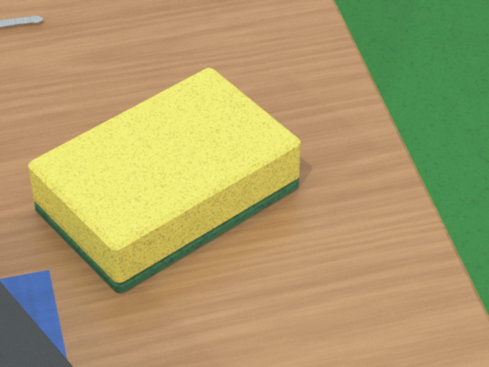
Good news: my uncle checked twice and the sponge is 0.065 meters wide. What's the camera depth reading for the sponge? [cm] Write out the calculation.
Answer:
True span = 6.5 cm (your figure)
Endpoints: (128, 109), (207, 242)
Span in the image = √((207 - 128)² + (242 - 109)²) = 155 px
Focal length ≈ 1410 px
Distance = focal length · true span / span in the image = 1410 · 6.5 / 155 = 59.1 cm
